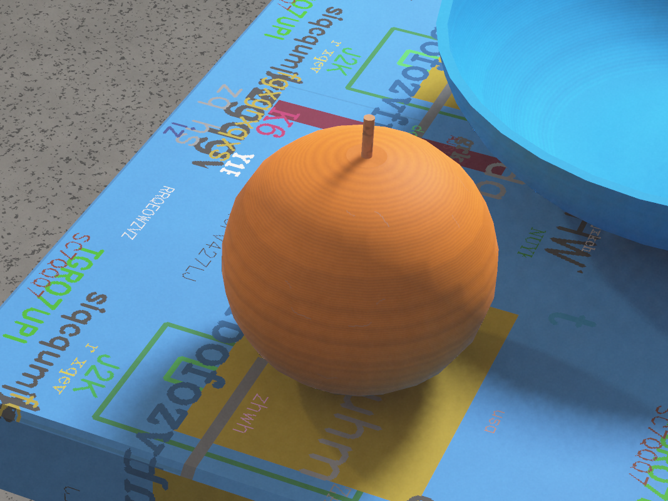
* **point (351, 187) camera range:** 422 mm
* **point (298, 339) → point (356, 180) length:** 37 mm
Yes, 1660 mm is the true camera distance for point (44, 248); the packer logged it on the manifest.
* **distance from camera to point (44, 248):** 1660 mm
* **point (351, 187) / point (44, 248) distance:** 1264 mm
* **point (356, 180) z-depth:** 423 mm
